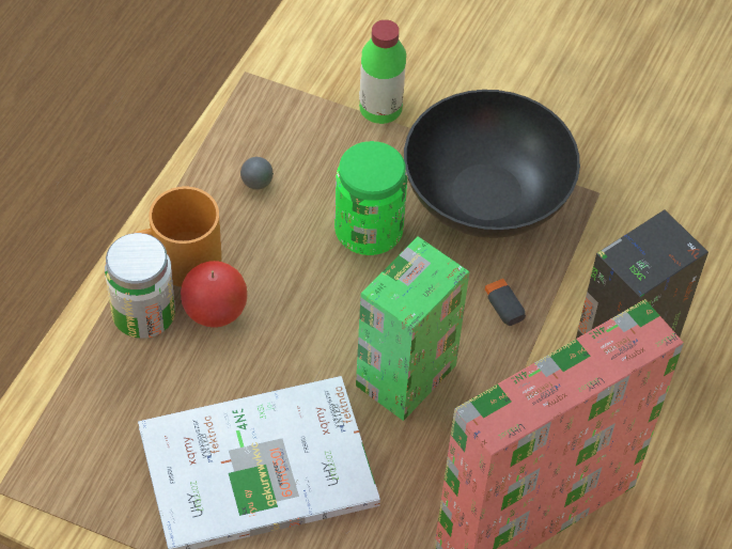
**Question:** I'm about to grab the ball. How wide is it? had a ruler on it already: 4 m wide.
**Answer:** I think there's been a mix-up: it looks like 0.04 m, not 4 m.

